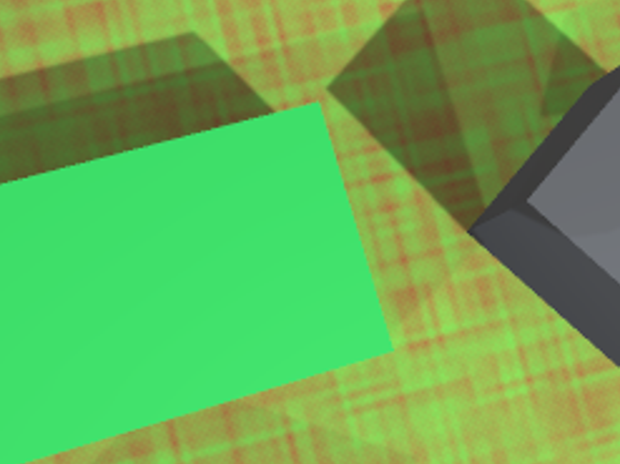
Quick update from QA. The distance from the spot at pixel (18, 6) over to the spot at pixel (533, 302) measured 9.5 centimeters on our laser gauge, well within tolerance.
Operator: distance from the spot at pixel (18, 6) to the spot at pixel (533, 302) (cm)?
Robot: 9.5
